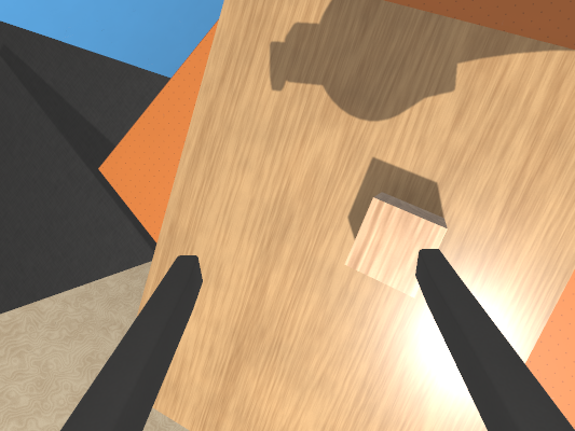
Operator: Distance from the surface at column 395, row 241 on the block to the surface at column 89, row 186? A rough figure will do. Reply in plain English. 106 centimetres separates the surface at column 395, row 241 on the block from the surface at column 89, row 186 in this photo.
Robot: In the real scene, the surface at column 395, row 241 on the block and the surface at column 89, row 186 are separated by 106 centimetres, point to point.
